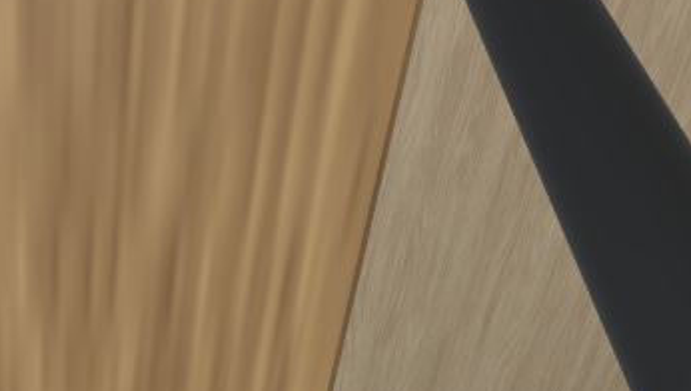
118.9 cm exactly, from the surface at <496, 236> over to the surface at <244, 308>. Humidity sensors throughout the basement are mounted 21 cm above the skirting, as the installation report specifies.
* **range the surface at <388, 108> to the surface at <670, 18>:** 110.2 cm
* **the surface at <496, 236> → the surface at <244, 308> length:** 118.9 cm
